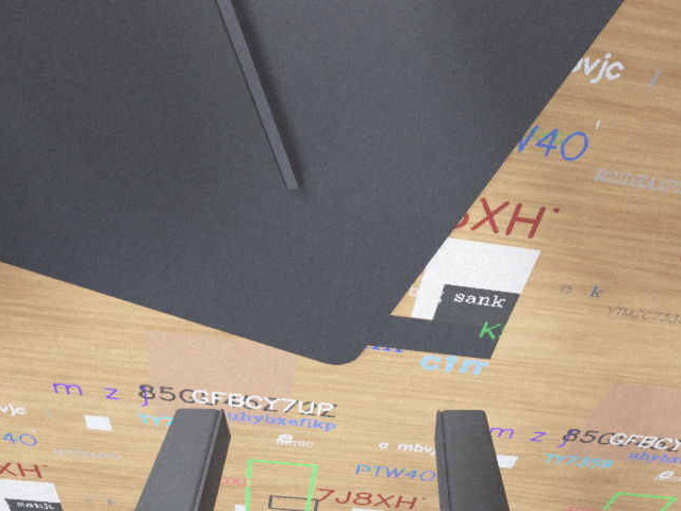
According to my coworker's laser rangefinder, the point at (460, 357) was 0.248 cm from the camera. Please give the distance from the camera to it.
That 0.248 cm doesn't fit this picture. I'd estimate 0.248 m.
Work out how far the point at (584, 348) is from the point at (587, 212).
0.073 m
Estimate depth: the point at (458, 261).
0.213 m
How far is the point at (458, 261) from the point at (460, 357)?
0.055 m
